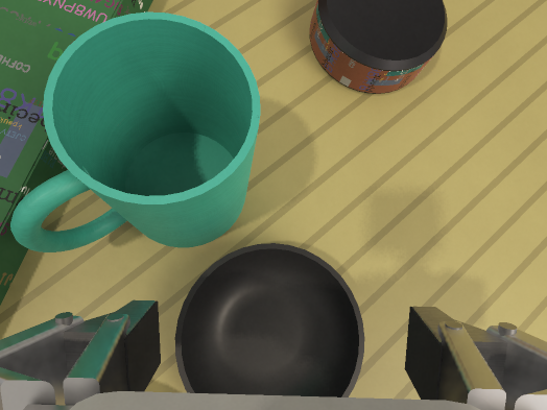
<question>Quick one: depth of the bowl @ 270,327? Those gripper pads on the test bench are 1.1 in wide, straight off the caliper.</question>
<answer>9 in</answer>
